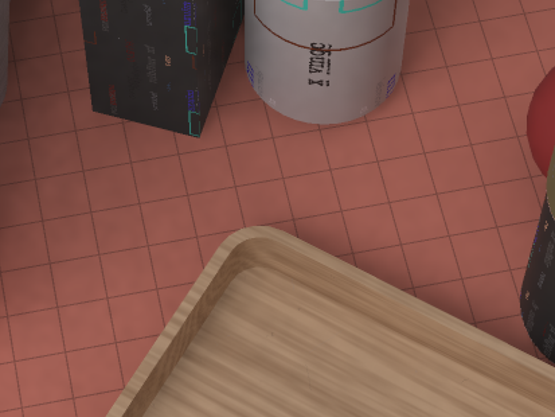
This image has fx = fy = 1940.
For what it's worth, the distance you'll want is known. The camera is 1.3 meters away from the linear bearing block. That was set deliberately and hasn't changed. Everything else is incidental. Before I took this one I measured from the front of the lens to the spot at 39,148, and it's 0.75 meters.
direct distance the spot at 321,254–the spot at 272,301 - 0.03 meters
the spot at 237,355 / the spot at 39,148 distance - 0.12 meters
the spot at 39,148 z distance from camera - 0.75 meters
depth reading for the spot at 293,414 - 0.69 meters
